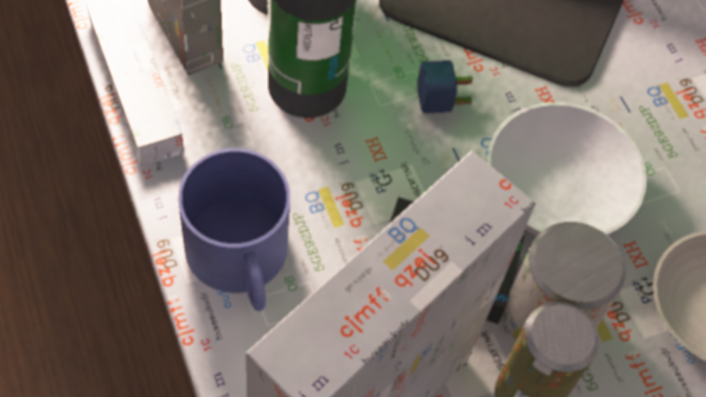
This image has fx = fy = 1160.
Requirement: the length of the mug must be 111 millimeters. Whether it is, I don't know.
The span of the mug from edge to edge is 87 millimeters.
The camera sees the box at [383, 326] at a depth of 683 millimeters.
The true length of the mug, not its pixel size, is 122 millimeters.
